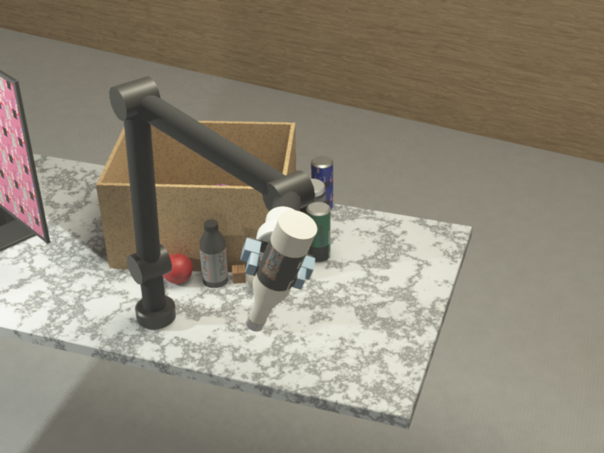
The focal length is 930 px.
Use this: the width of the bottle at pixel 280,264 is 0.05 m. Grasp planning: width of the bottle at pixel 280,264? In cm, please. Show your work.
True span ≈ 5.0 cm (given)
There's nothing to calculate: the width is 5.0 cm.
